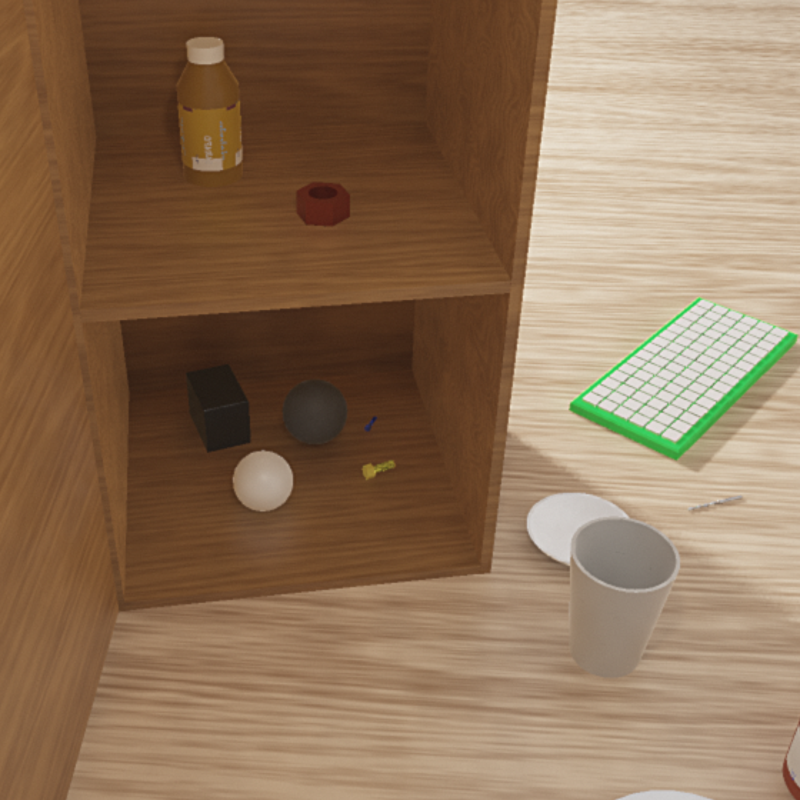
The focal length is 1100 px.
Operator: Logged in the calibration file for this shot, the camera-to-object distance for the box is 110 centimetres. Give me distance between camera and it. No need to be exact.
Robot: 110 centimetres
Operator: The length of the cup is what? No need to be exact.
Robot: 13 centimetres
